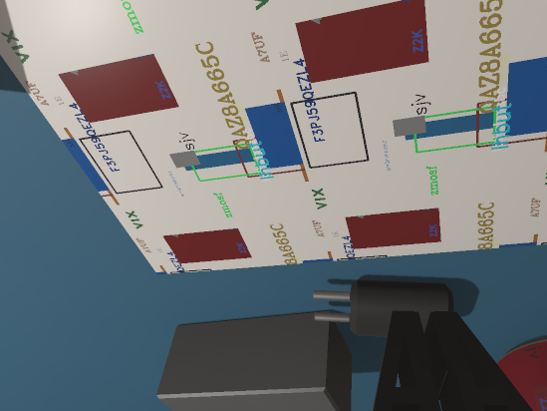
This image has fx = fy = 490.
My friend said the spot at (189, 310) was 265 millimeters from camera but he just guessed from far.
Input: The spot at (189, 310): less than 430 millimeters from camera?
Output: yes
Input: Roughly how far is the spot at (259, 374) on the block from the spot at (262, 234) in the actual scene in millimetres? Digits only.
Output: 75
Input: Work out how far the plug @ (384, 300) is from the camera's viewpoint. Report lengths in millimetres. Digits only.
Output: 223
